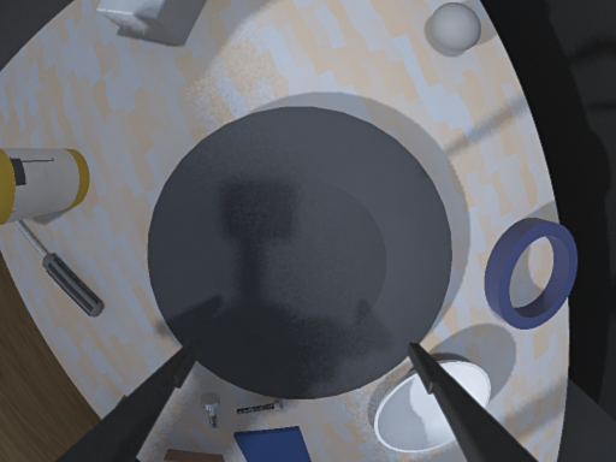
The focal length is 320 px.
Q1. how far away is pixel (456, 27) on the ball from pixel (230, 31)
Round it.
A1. ~17 cm

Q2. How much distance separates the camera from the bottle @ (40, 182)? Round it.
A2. ~16 cm

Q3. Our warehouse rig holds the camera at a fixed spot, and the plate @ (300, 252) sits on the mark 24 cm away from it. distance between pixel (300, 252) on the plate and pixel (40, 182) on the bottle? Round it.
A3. ~20 cm

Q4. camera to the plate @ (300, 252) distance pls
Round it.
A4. 24 cm

